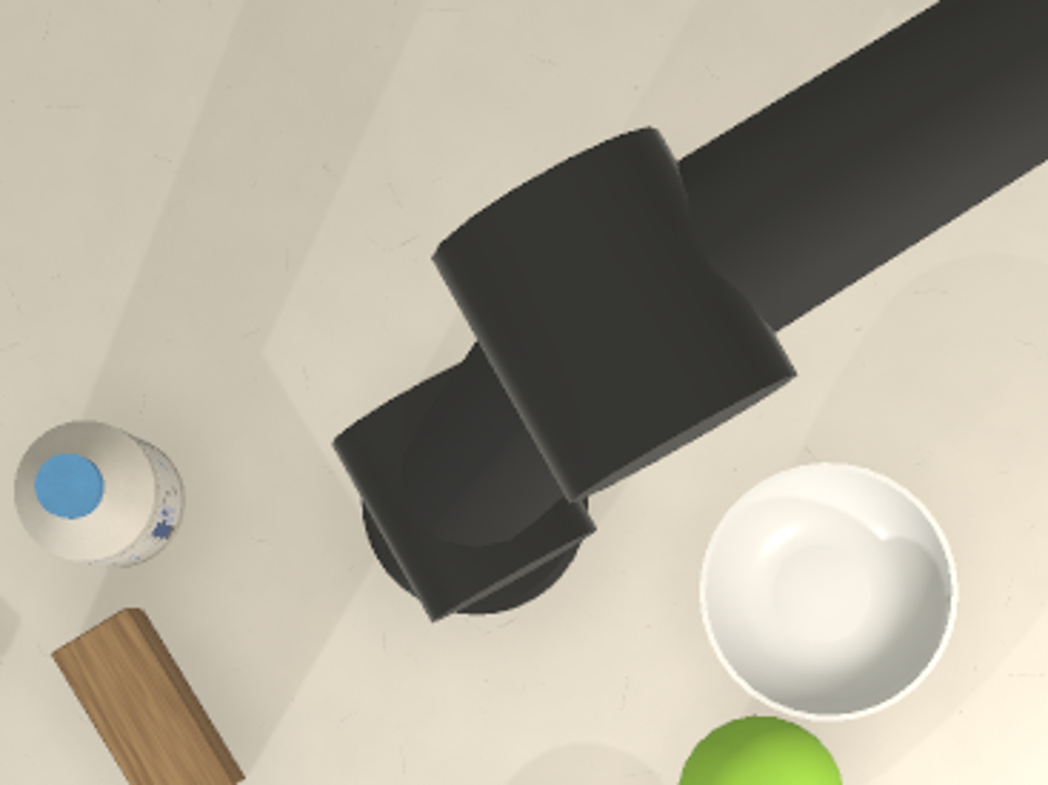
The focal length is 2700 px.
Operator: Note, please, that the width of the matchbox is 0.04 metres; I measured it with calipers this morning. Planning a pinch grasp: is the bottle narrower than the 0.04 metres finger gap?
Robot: no
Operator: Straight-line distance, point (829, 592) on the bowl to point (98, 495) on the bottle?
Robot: 0.38 metres
